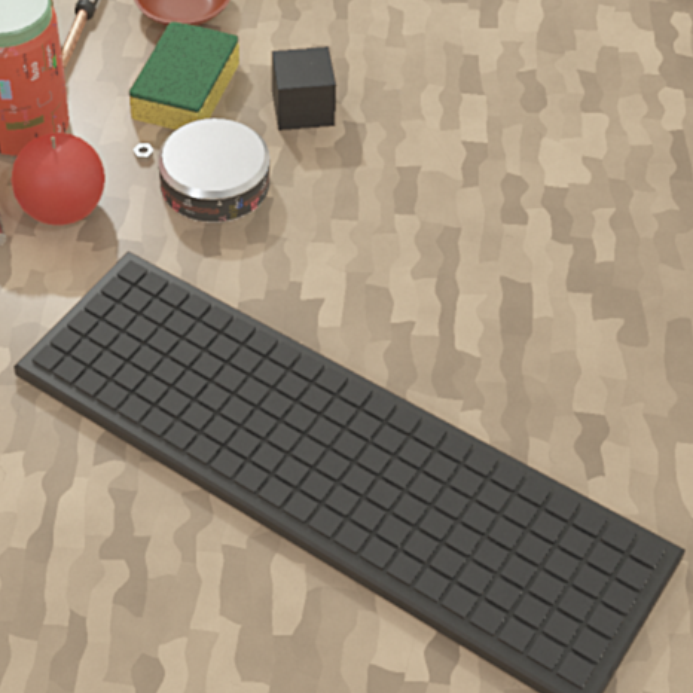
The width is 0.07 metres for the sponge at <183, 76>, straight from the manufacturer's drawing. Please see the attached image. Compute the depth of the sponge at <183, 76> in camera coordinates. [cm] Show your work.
Real size = 7.0 cm, as given
Edge pixels: (150, 58), (220, 96)
Size in pixels = sqrt((220 - 150)^2 + (96 - 58)^2) = 80 px
Focal length: about 1620 px
Distance from the camera = focal length * real size / size in pixels = 1620 * 7.0 / 80 = 141.8 cm
